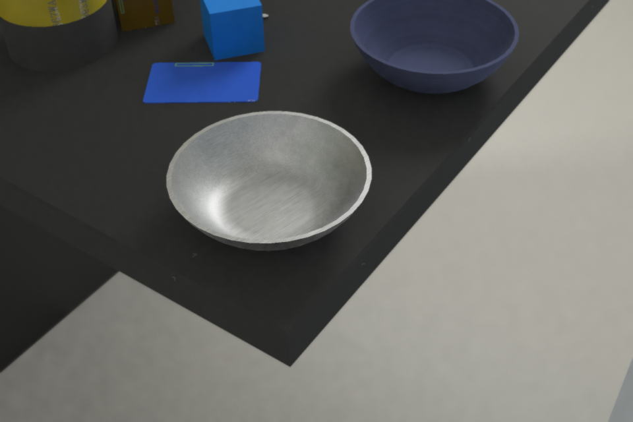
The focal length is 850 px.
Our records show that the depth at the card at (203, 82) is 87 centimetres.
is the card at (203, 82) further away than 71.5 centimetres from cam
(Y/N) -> Y
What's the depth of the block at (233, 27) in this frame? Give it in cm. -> 88.4
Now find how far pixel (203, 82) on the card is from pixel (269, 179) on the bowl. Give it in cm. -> 17.5
